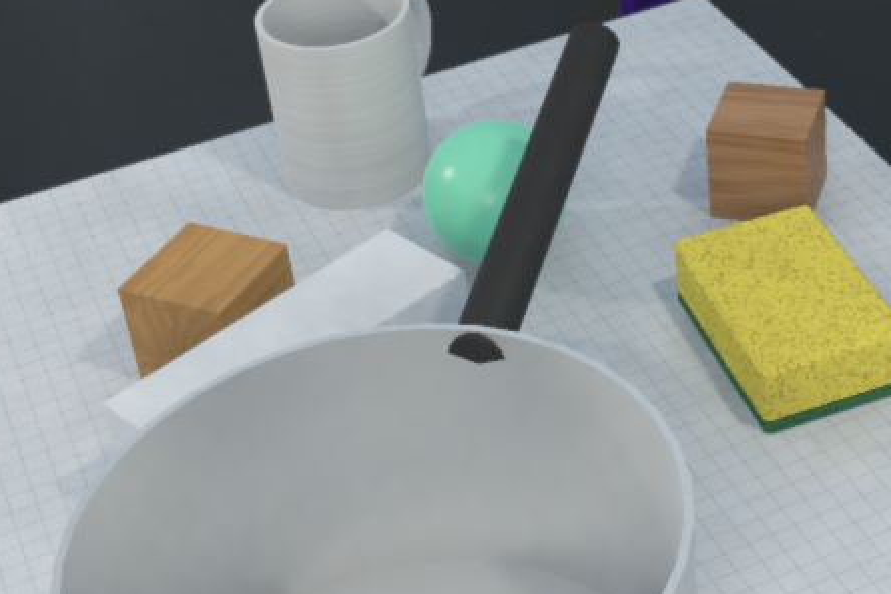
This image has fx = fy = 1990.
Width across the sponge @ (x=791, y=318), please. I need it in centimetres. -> Approximately 7.2 centimeters.
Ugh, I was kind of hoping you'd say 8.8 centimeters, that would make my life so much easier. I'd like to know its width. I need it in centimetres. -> Approximately 7.2 centimeters.
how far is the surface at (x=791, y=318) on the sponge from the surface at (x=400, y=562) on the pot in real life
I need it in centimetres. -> Approximately 18.8 centimeters.
